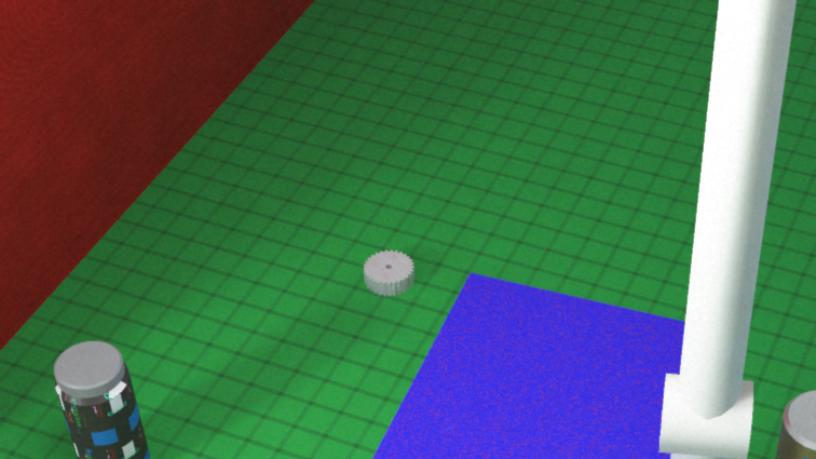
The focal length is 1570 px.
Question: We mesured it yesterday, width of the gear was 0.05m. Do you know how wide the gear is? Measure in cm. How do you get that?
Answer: Physical size = 5.0 cm, as given
No estimate is needed, so the answer is 5.0 cm.
